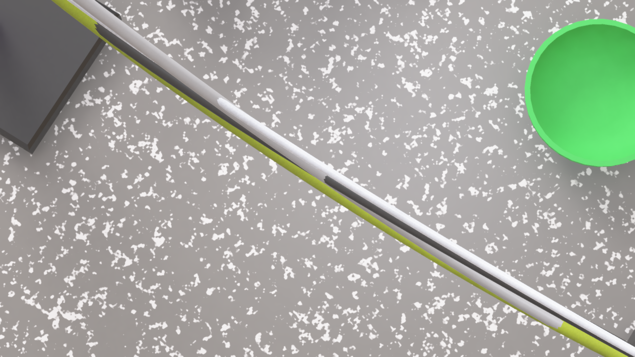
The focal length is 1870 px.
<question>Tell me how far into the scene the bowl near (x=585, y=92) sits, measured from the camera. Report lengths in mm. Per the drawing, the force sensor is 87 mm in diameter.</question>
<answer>1040 mm.</answer>
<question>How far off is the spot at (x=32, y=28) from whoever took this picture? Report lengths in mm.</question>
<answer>1038 mm.</answer>
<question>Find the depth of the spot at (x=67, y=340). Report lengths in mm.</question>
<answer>1020 mm.</answer>
